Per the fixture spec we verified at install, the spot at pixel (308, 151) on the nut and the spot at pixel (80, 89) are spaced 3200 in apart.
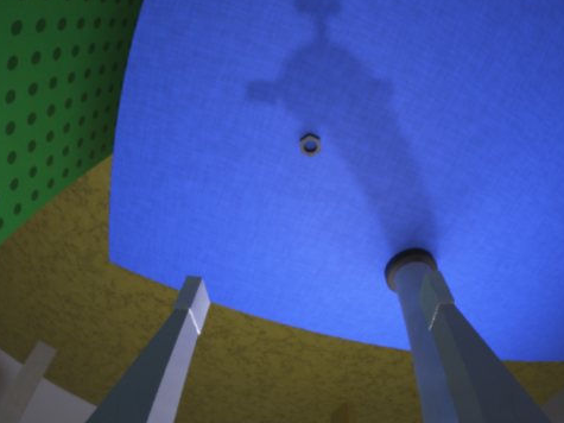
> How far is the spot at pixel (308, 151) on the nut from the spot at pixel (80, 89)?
About 22.1 in, going by the photo. Is 3200 in a typo?
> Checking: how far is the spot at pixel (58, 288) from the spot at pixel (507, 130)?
~101.4 in.
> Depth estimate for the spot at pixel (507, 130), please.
~13.9 in.
